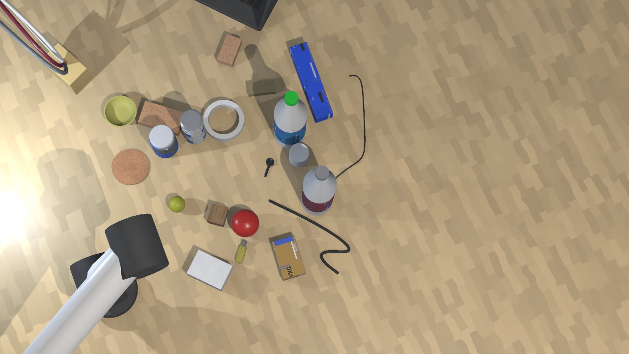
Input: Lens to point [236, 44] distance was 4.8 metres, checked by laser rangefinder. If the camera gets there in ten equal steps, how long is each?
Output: 0.48 metres
